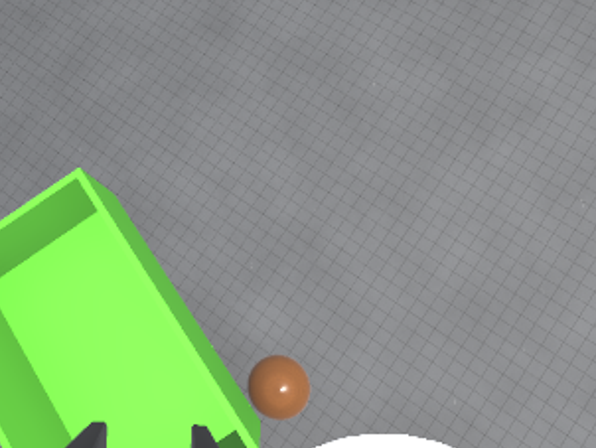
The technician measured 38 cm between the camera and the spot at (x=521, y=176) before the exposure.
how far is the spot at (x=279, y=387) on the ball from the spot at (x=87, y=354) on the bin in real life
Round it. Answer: about 13 cm
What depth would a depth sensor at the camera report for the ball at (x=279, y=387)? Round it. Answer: about 31 cm
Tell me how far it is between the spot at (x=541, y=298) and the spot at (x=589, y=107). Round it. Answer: about 13 cm
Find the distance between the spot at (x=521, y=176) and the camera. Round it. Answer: 38 cm
